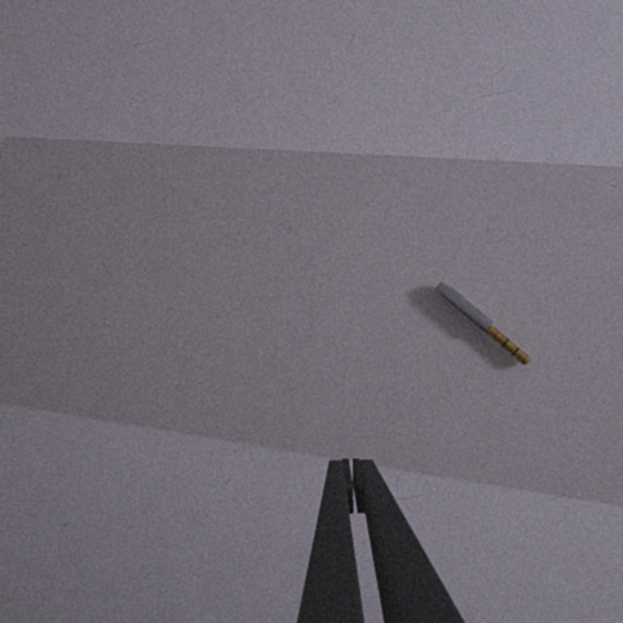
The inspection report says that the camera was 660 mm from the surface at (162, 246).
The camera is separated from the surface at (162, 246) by 660 mm.
